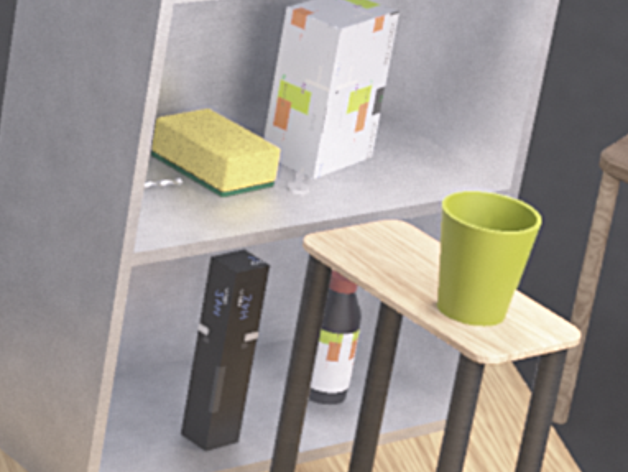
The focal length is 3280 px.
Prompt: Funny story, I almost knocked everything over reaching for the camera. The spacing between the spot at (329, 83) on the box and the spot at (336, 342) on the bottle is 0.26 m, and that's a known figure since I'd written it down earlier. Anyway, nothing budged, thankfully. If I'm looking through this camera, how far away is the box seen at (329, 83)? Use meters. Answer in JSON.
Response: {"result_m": 2.8}

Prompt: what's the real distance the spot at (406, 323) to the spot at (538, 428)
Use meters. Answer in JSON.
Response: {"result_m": 0.42}

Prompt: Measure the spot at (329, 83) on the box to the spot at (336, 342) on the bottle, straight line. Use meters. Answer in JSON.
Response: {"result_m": 0.26}

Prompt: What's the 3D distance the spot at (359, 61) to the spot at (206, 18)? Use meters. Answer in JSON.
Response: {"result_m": 0.14}

